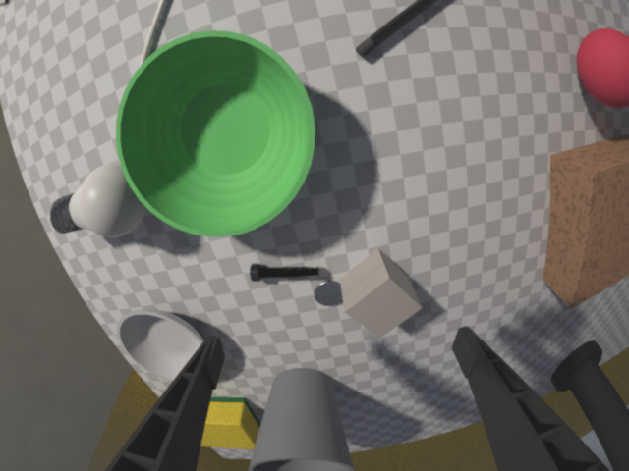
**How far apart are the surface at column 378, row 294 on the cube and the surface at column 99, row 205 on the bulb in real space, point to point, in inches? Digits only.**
6.7

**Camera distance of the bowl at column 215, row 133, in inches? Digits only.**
6.3

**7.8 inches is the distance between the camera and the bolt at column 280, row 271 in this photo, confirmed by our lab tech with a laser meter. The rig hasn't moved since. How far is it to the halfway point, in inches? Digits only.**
3.9

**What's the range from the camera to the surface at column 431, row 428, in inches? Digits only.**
13

